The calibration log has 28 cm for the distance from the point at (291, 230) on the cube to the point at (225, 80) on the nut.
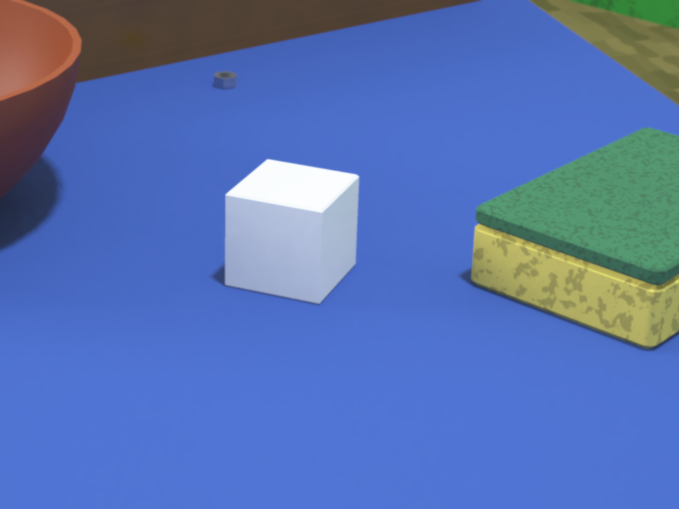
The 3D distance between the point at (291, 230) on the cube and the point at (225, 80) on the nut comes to 28 cm.
